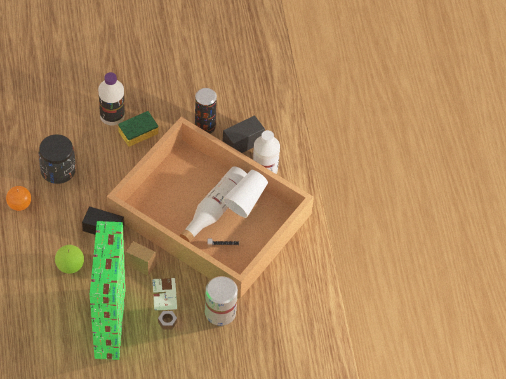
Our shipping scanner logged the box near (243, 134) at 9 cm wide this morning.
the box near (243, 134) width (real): 9 cm
